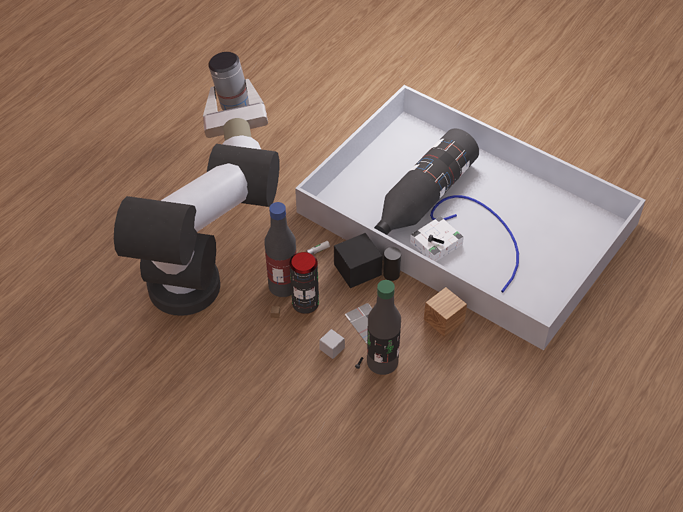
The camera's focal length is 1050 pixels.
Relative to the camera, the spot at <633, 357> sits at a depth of 2m.
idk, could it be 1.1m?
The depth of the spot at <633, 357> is 2m.
